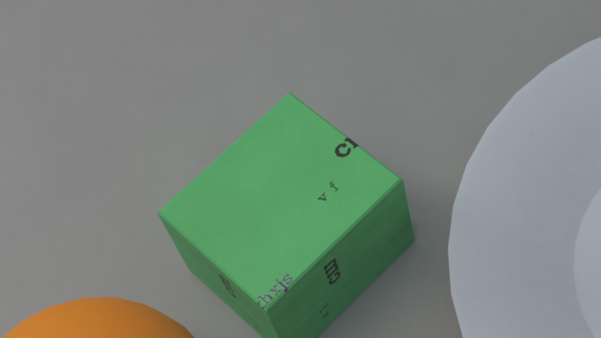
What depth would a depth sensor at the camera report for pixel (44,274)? ~458 millimetres.
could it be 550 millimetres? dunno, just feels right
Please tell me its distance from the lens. ~458 millimetres.
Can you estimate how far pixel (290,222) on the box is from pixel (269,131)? ~37 millimetres.
